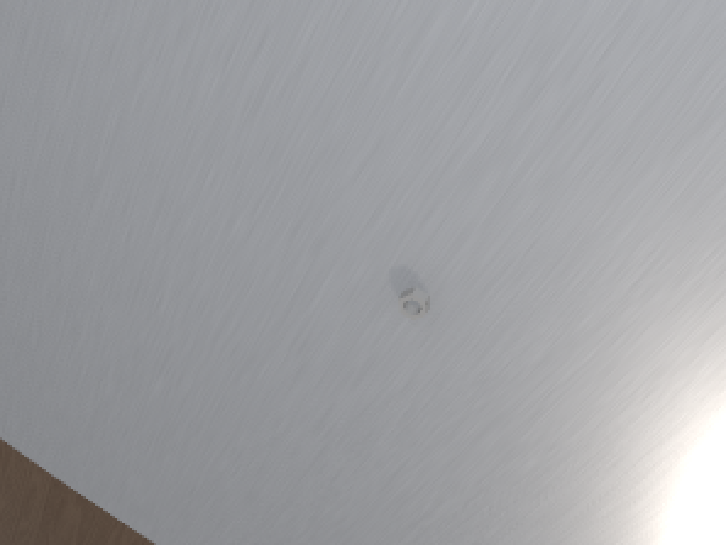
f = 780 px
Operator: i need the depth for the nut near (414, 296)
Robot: About 35.4 centimeters.
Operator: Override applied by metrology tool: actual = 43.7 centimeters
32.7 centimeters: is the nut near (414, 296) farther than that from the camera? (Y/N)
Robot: Y
